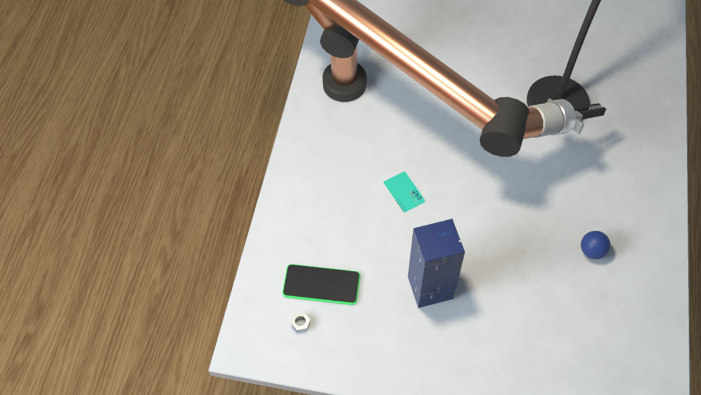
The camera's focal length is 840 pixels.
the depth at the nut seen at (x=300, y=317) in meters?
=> 1.59 metres
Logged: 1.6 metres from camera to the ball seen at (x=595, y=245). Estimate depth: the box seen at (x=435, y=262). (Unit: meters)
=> 1.43 metres
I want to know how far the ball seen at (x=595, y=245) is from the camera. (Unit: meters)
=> 1.6 metres
